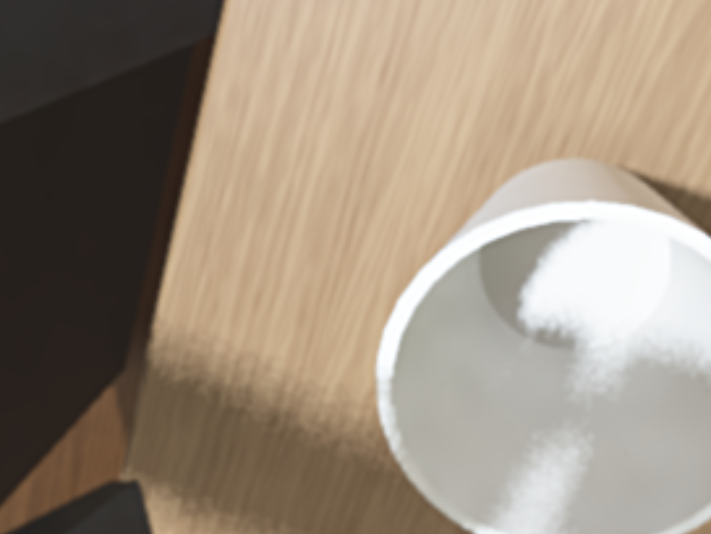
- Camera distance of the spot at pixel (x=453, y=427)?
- The range from the camera to the spot at pixel (x=453, y=427) is 22.2 centimetres.
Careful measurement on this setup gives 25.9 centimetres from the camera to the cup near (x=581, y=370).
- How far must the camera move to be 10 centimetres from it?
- It works out to 15.9 centimetres.
